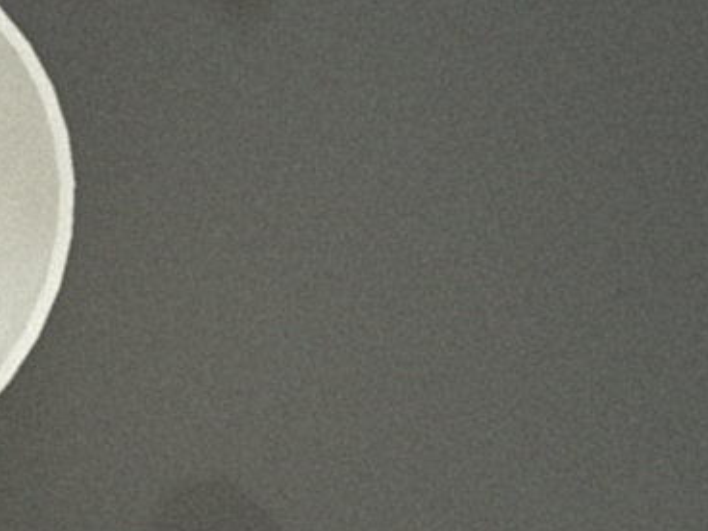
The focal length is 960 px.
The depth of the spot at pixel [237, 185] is 25.9 cm.
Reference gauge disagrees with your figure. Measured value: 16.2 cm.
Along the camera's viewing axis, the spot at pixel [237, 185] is 16.2 cm out.
